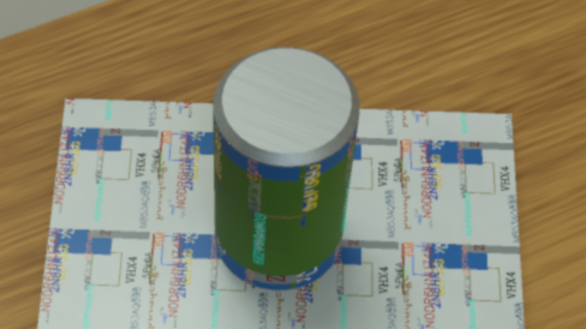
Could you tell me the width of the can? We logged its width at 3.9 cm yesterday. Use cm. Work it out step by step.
Real span ≈ 3.9 cm (as stated)
No estimate is needed, so the answer is 3.9 cm.
